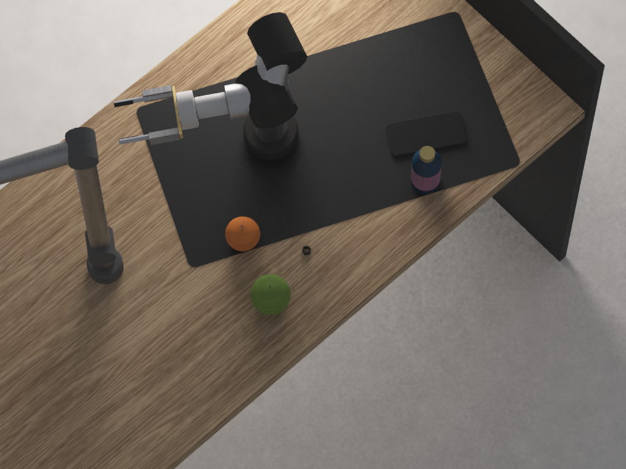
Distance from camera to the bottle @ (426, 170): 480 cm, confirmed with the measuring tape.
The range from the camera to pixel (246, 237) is 479 cm.
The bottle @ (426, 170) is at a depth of 480 cm.
